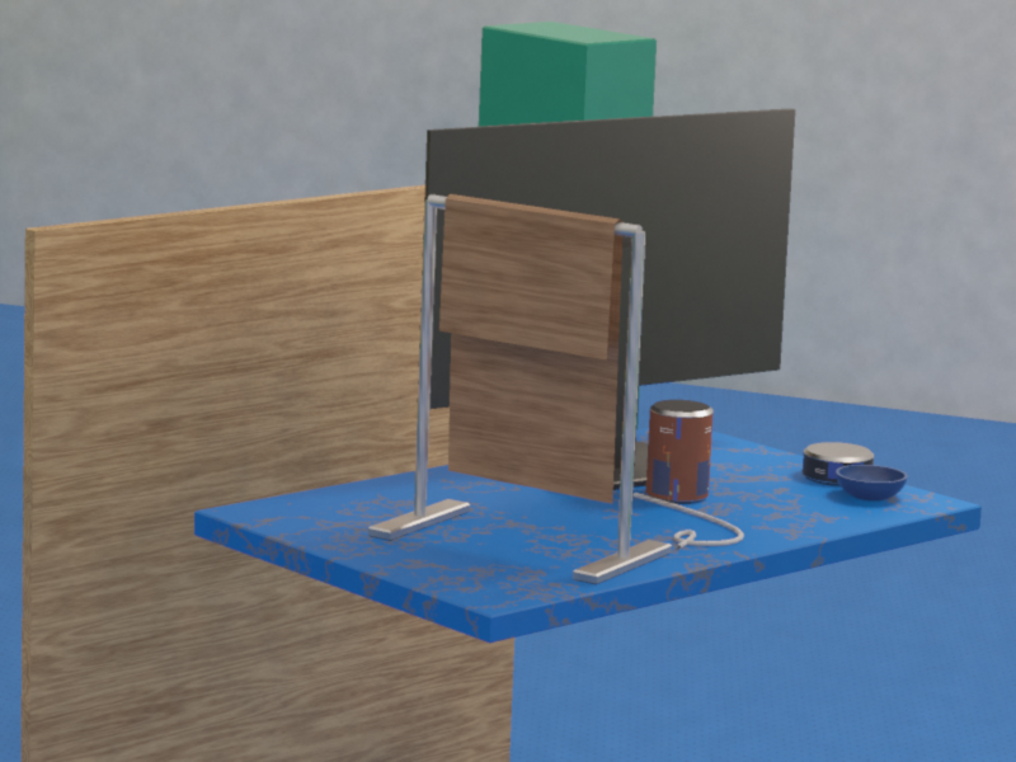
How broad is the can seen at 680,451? Approximately 0.07m
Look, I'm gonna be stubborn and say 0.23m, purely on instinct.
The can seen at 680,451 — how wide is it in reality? Approximately 0.07m
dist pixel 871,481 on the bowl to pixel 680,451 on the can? Approximately 0.23m
